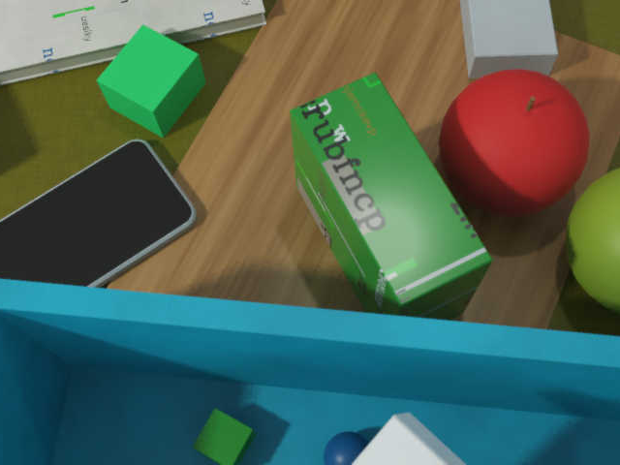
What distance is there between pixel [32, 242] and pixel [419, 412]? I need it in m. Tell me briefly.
Straight-line distance, pixel [32, 242] to pixel [419, 412]: 0.24 m.
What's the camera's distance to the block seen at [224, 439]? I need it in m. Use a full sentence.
Relative to the camera, the block seen at [224, 439] sits at a depth of 0.41 m.
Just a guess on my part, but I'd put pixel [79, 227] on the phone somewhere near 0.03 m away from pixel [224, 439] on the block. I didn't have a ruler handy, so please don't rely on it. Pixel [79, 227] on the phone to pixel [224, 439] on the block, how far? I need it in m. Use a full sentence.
The distance from pixel [79, 227] on the phone to pixel [224, 439] on the block is 0.15 m.
